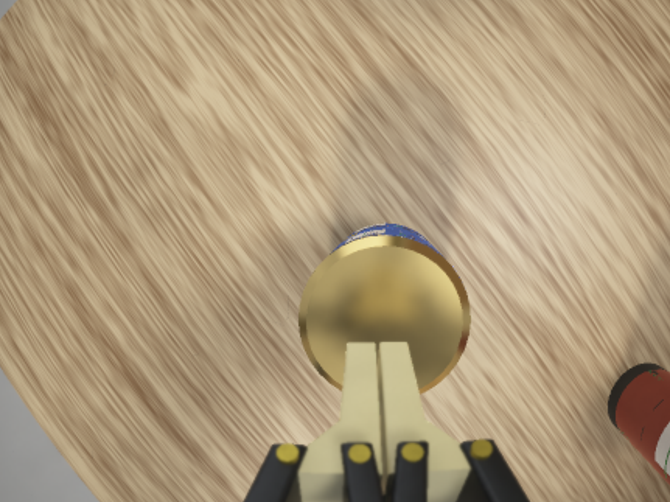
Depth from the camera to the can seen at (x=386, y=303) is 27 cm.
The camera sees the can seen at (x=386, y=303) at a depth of 27 cm.
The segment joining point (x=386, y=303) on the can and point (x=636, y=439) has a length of 26 cm.
